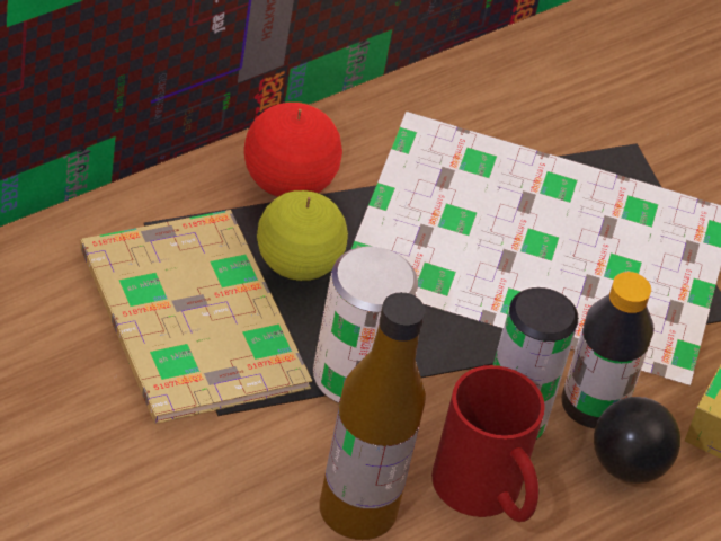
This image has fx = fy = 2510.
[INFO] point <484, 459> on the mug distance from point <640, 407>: 0.14 meters
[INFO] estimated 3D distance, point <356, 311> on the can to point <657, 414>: 0.25 meters
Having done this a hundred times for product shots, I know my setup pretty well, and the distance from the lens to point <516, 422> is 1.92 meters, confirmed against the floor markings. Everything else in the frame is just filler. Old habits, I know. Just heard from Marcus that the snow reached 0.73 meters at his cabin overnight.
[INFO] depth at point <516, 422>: 1.92 meters
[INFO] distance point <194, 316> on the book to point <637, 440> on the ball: 0.36 meters
